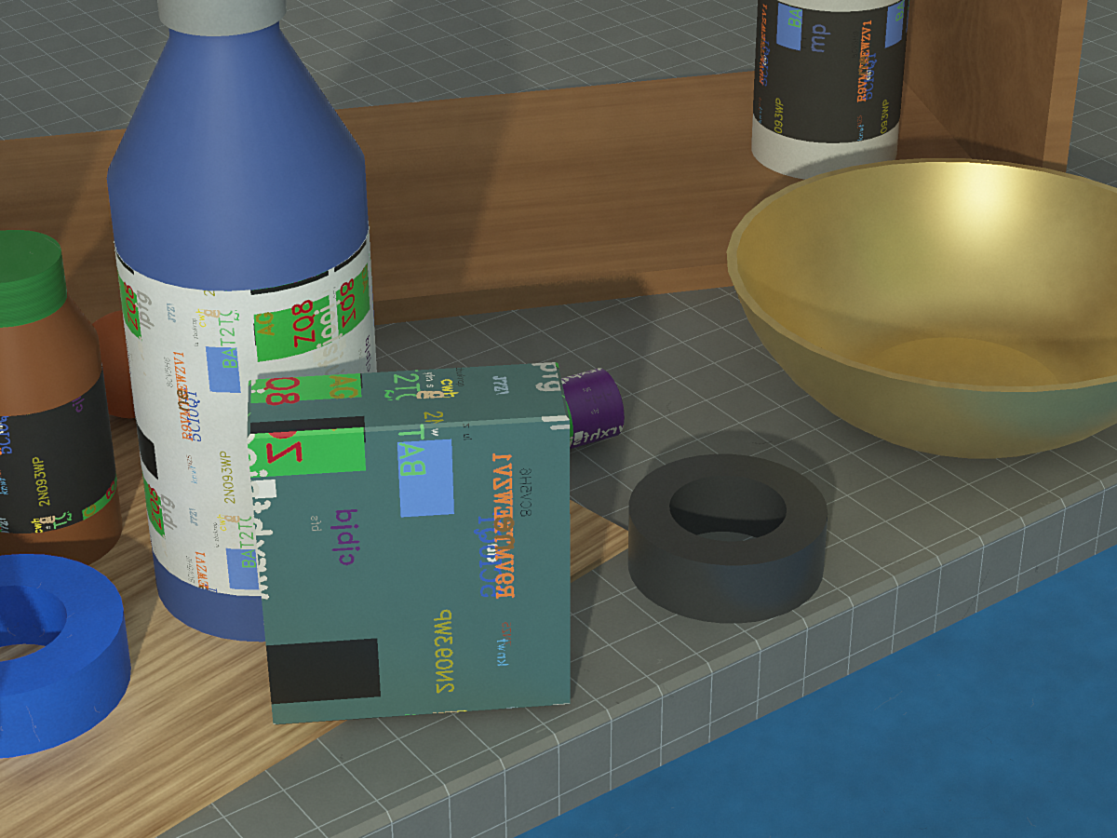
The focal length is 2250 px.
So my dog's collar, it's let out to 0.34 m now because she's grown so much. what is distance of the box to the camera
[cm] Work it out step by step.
Physical span: about 7.4 cm
Endpoints: (257, 552), (569, 534)
Span in the image = sqrt((569 - 257)^2 + (552 - 534)^2) = 313 px
Depth = focal length * physical span / span in the image = 2250 * 7.4 / 313 = 53.2 cm
